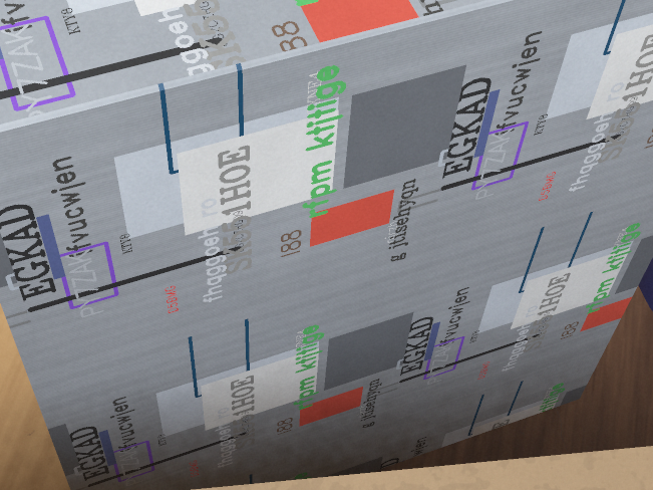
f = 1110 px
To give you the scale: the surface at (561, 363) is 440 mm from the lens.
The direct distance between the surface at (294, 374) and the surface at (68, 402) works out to 75 mm.
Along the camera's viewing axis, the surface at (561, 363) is 440 mm out.
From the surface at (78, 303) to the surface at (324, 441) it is 157 mm.
